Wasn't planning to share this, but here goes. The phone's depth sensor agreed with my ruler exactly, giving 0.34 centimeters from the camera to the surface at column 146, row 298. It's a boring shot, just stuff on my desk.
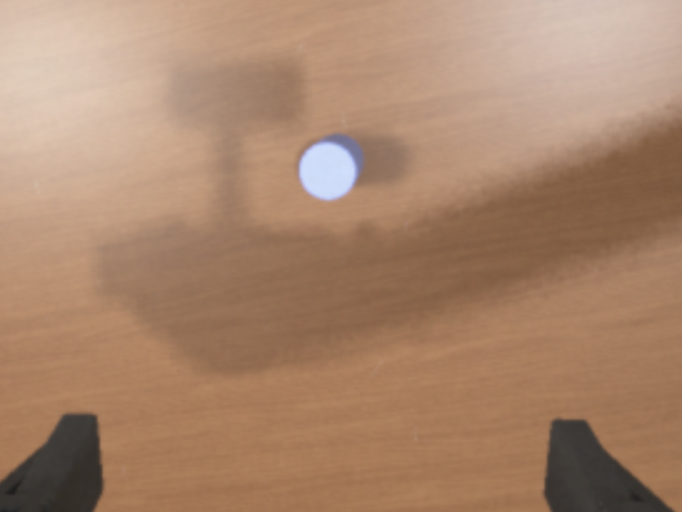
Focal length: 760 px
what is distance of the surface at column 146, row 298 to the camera 0.34 centimeters can't be right. It looks like about 47.6 centimeters.
